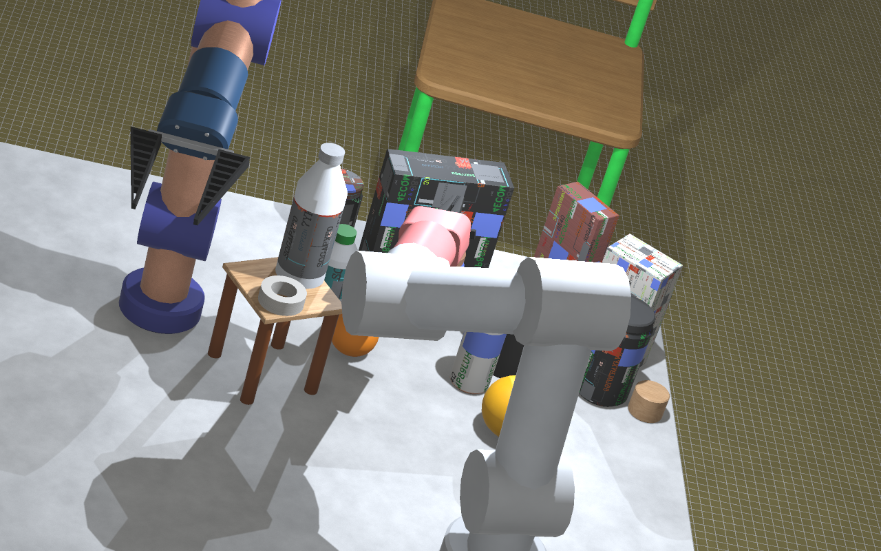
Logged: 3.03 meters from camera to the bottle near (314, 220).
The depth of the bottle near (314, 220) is 3.03 meters.
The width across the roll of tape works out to 0.07 meters.
